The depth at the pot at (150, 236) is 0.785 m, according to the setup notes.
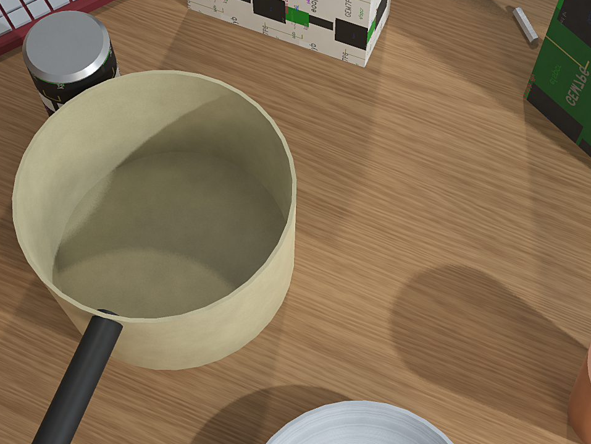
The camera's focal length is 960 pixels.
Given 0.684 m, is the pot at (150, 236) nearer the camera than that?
No
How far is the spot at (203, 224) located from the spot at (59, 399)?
0.228 m
